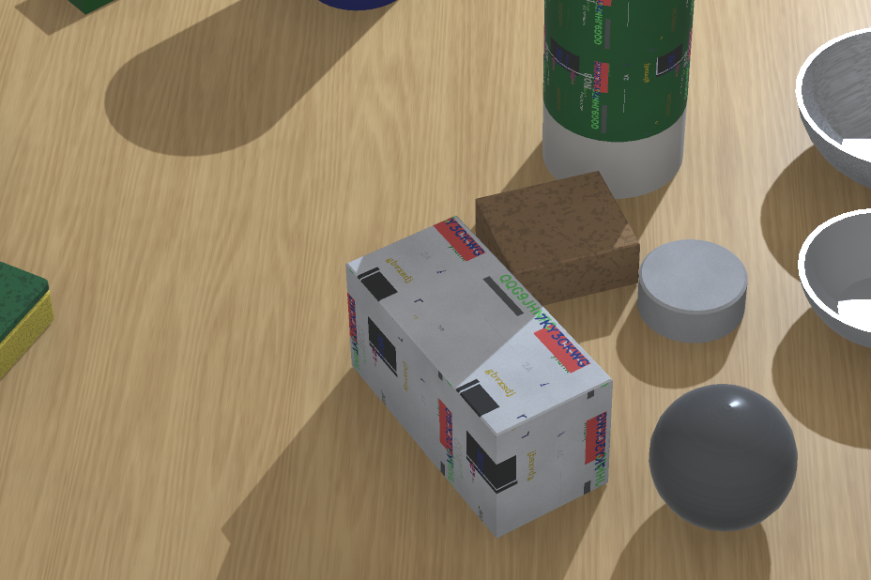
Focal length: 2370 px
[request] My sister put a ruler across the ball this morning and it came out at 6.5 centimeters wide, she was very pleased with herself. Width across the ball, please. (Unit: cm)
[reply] 6.5 centimeters
